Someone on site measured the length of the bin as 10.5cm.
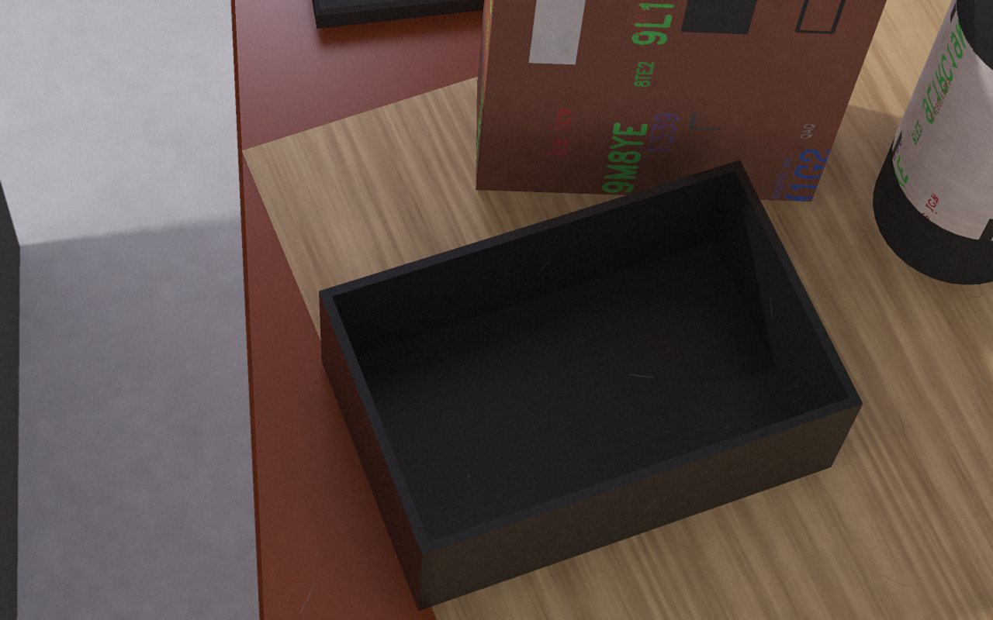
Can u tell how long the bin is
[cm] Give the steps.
Real size = 10.5 cm, as given
There's nothing to calculate: the length is 10.5 cm.
